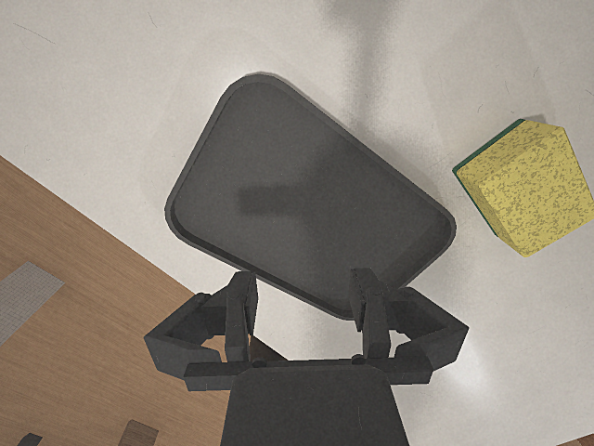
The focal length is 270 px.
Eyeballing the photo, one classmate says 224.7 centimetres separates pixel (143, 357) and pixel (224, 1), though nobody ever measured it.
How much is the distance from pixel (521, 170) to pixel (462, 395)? 38.5 centimetres
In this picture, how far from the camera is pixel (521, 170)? 19.9 centimetres
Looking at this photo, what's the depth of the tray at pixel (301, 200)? 24.4 centimetres
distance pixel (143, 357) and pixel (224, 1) 209.8 centimetres
